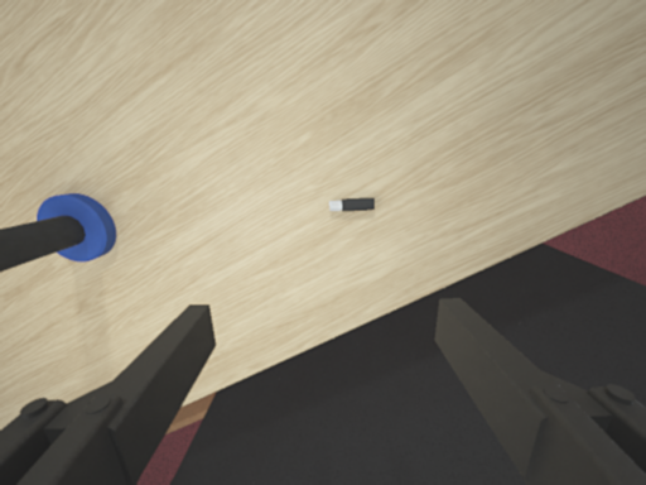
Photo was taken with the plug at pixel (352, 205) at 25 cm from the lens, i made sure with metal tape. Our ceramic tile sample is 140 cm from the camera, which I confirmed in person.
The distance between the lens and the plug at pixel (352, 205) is 25 cm.
